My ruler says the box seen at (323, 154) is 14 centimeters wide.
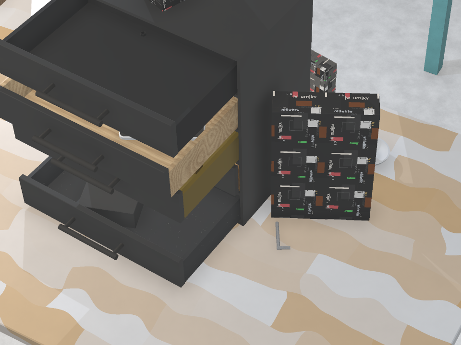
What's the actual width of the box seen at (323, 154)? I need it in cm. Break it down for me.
Real span ~ 14.0 cm (given)
Answer: 14.0 cm
